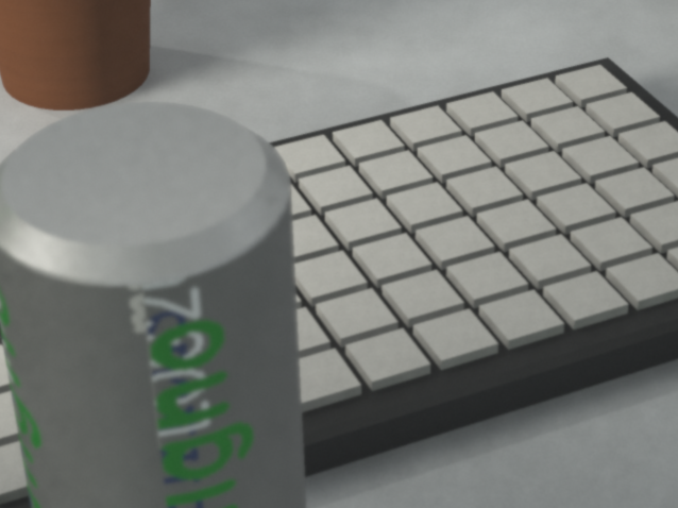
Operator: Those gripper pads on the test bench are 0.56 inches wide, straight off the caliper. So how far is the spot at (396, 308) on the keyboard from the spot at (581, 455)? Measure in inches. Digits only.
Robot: 2.5
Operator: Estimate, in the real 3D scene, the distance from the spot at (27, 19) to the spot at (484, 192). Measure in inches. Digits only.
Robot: 6.3
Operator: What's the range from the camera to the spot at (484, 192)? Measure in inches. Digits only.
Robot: 20
